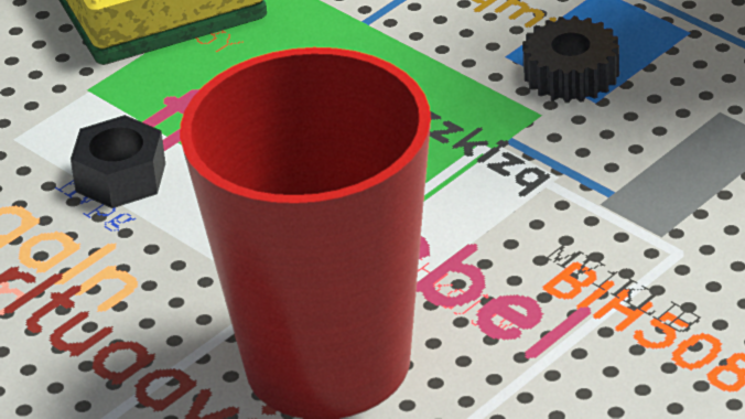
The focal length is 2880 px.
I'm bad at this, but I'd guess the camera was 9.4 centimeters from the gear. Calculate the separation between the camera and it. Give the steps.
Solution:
Physical size: about 3.0 cm
Edge pixels: (524, 58), (618, 58)
Apparent size = 618 - 524 = 94 px
Depth = focal length * physical size / apparent size = 2880 * 3.0 / 94 = 91.9 cm
